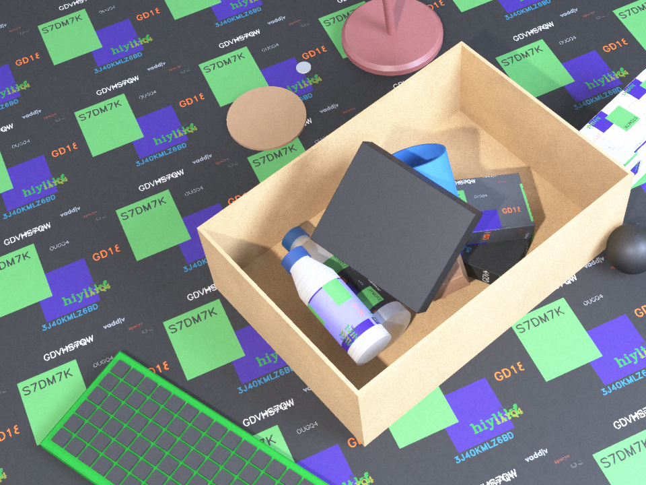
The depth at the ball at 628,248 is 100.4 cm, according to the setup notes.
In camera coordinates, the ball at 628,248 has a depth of 100.4 cm.
